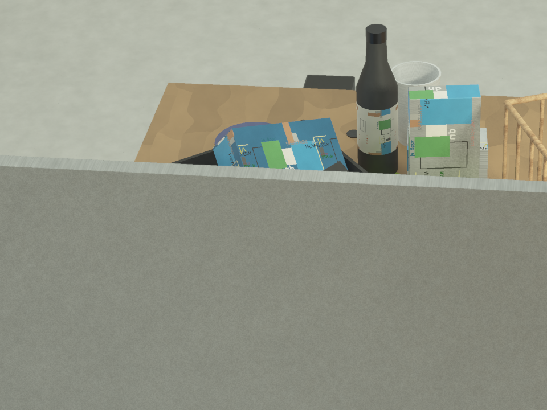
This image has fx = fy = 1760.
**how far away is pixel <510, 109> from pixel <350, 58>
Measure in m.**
2.5 m

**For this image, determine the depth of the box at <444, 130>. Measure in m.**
2.41 m

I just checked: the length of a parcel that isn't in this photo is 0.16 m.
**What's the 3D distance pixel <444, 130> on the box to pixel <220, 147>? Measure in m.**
0.31 m

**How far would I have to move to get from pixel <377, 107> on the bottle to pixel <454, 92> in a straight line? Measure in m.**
0.15 m

